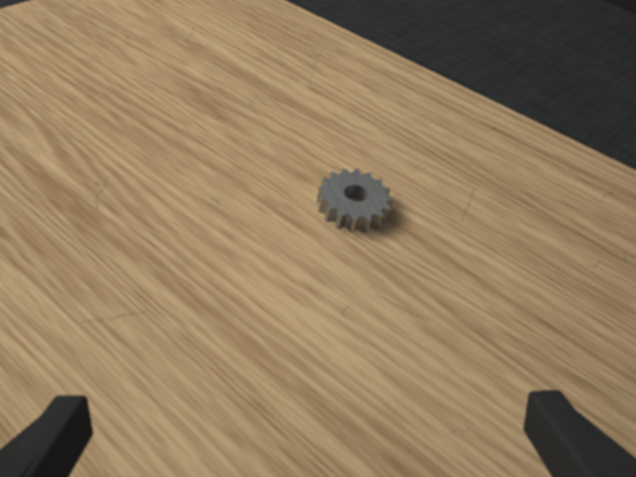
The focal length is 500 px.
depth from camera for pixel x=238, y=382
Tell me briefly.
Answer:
Roughly 0.146 metres.
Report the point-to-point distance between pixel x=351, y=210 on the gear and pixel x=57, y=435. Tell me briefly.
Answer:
I'd say 0.125 metres.
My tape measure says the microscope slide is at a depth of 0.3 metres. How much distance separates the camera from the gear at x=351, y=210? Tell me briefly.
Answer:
0.189 metres, roughly.
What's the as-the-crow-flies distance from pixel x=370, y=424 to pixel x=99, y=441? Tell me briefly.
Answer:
About 0.074 metres, straight-line.
